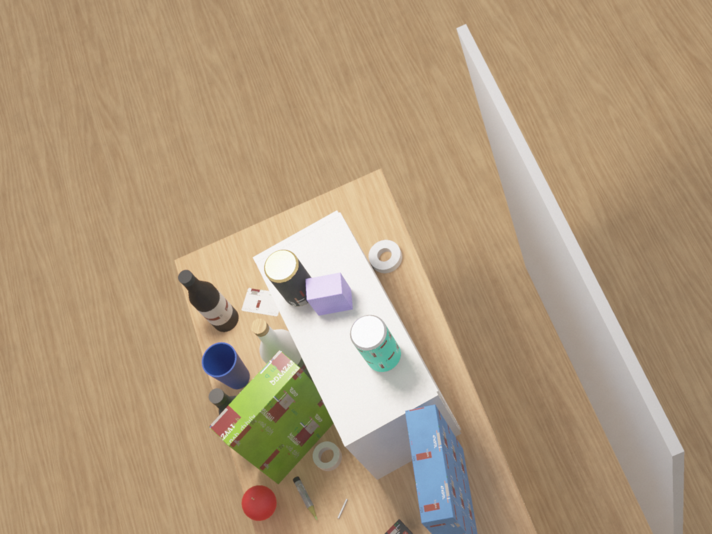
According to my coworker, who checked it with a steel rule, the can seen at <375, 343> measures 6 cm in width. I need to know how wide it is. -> 6 cm, as you mentioned.
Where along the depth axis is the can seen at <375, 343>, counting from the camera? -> 182 cm from the camera.
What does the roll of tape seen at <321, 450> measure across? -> 6 cm
